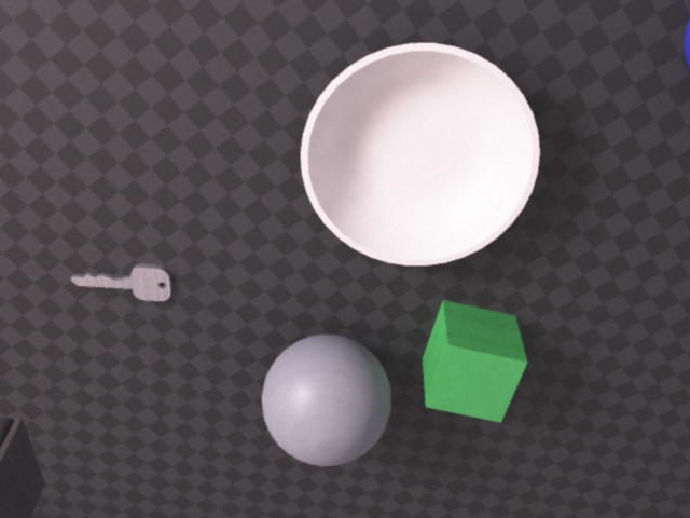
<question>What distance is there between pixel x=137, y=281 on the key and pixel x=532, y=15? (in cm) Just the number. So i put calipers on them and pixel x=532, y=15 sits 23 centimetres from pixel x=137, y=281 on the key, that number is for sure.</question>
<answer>23</answer>
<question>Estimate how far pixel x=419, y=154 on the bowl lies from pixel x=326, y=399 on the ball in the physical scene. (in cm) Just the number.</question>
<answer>12.2</answer>
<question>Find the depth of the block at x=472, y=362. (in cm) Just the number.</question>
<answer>35.8</answer>
